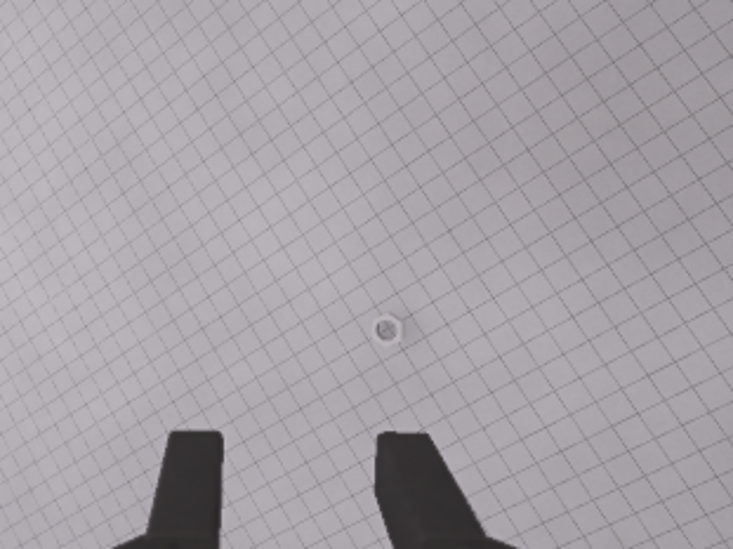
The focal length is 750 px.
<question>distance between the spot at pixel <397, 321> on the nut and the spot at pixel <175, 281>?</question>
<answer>Estimated: 8.1 cm.</answer>
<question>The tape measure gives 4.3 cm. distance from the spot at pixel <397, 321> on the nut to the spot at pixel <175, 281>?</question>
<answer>4.3 cm</answer>
